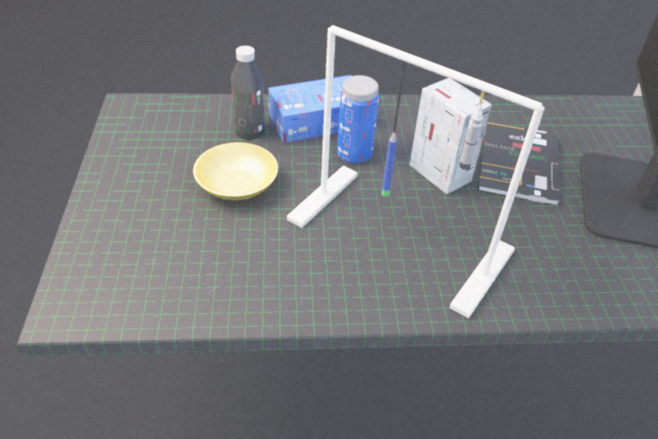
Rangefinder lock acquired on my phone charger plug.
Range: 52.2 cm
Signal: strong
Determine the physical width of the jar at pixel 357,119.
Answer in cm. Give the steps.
Distance ≈ 104.5 cm
Opposite edges: (339, 117), (376, 121)
Apparent span = sqrt((376 - 339)^2 + (121 - 117)^2) = 37 px
Focal length ≈ 620 px
Real span = distance * apparent span / focal length = 104.5 * 37 / 620 = 6.2 cm
